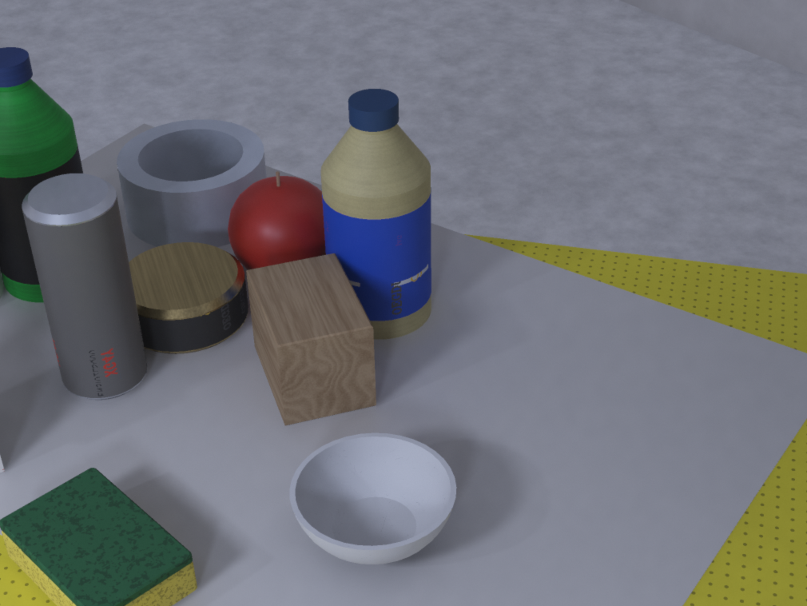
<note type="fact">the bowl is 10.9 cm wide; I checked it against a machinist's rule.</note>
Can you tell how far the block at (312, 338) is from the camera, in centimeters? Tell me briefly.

The depth of the block at (312, 338) is 93.6 cm.

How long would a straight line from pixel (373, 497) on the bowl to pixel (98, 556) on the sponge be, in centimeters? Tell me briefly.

Straight-line distance, pixel (373, 497) on the bowl to pixel (98, 556) on the sponge: 19.4 cm.

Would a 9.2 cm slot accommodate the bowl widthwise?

no

